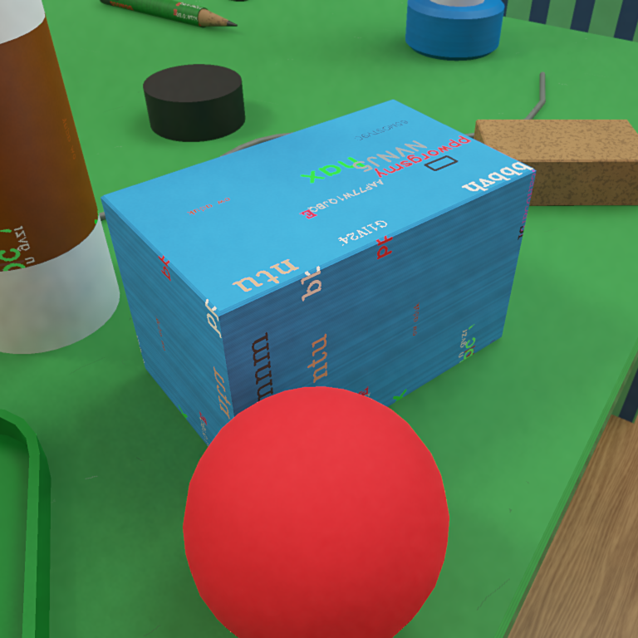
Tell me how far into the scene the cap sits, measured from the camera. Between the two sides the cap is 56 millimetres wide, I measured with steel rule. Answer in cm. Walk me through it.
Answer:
True size = 5.6 cm (your figure)
Edge pixels: (147, 108), (242, 97)
Size in pixels = sqrt((242 - 147)^2 + (108 - 97)^2) = 96 px
Focal length ≈ 680 px
Depth = focal length * true size / size in pixels = 680 * 5.6 / 96 = 39.7 cm
